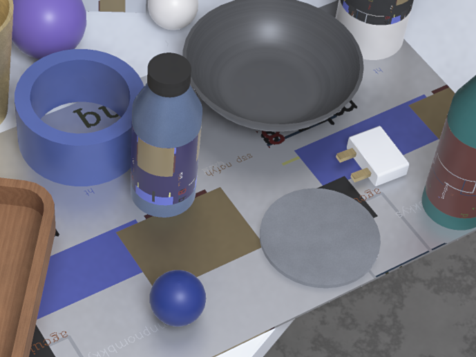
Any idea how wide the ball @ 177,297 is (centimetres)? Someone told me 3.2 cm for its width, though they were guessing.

About 3.9 cm.

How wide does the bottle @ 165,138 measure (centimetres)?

About 4.9 cm.

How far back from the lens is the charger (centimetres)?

About 98.7 cm.

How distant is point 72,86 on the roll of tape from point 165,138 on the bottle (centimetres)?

About 15.3 cm.

